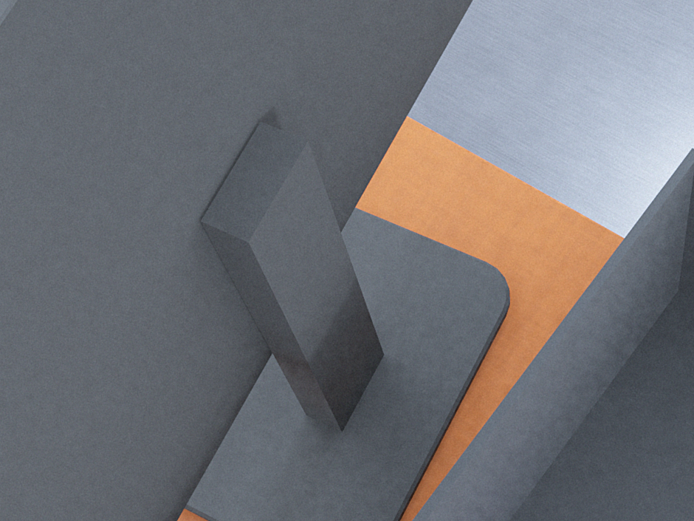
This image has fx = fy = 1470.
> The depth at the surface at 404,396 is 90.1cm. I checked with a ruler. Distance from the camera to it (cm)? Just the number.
90.1
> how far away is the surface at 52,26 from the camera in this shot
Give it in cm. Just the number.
49.6
